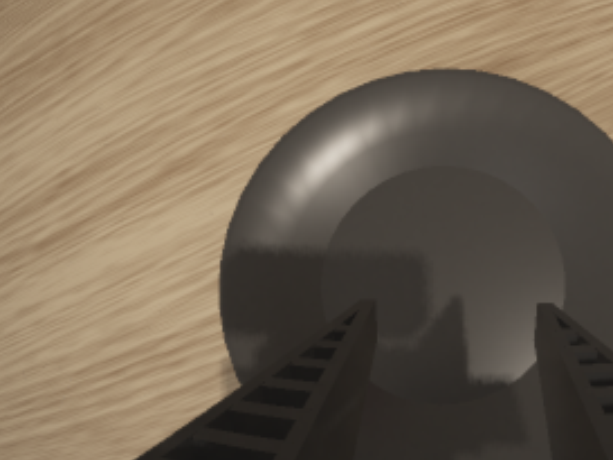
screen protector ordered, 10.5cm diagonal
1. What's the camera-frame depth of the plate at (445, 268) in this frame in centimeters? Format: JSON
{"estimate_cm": 18.5}
